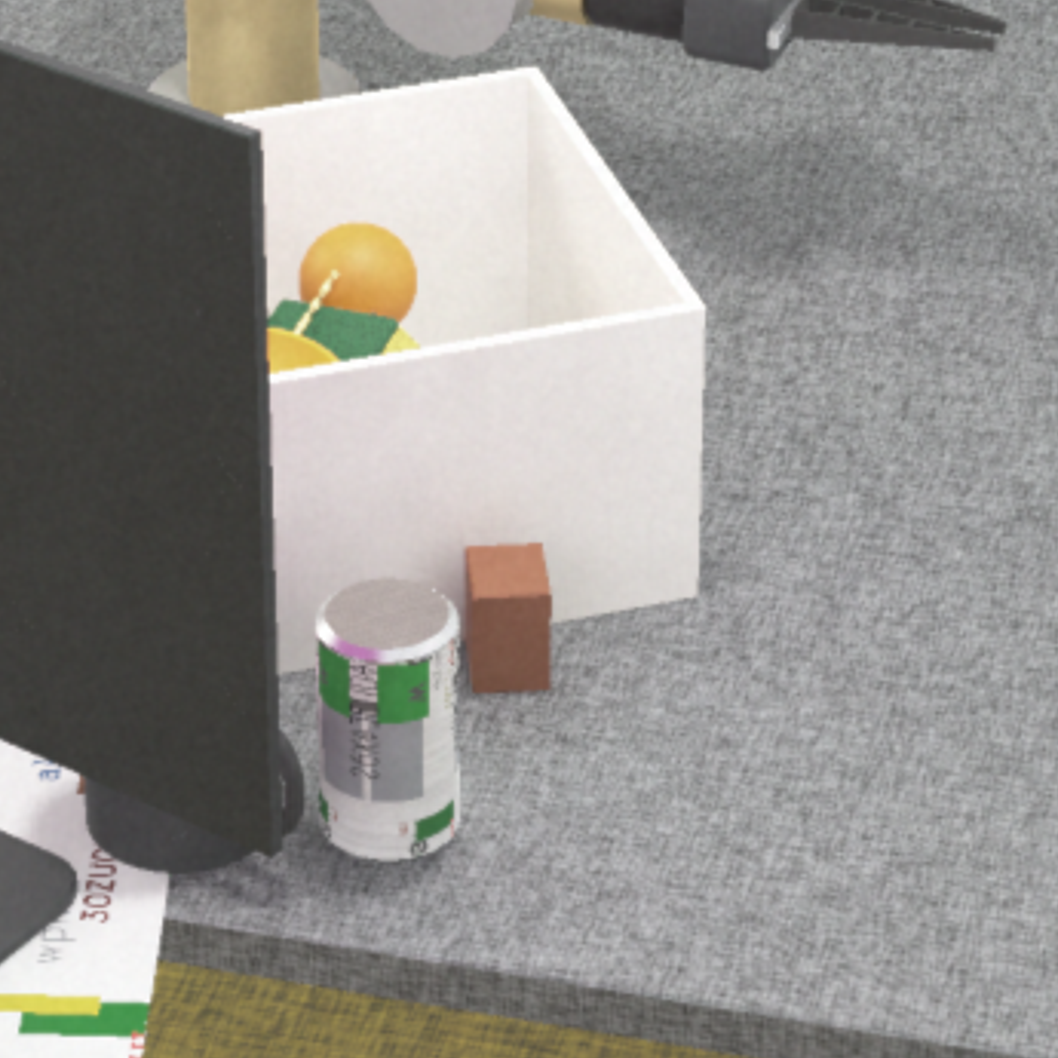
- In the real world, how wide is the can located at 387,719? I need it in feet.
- 0.2 ft
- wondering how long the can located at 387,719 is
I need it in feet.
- 0.4 ft
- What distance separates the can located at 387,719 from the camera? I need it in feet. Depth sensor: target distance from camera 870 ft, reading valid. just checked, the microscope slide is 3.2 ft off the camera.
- I think there's been a mix-up: it looks like 7.7 ft, not 870 ft.
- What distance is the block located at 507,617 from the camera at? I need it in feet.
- 8.1 ft
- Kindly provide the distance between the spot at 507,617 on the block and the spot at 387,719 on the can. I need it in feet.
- 0.5 ft
